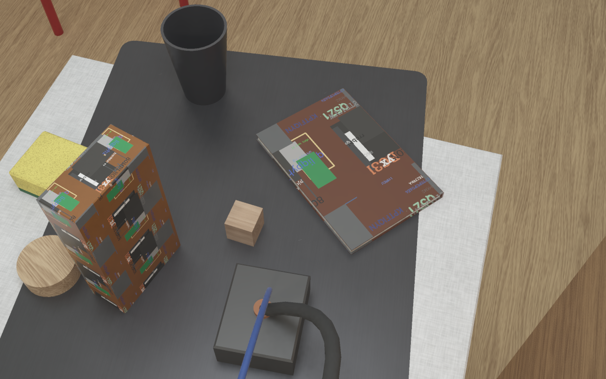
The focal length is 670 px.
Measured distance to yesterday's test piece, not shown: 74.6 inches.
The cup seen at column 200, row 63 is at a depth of 29 inches.
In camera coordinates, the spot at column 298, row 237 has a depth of 27.9 inches.
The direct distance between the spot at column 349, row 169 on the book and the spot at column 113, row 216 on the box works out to 11.1 inches.
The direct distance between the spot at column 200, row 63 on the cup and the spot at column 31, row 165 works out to 8.3 inches.
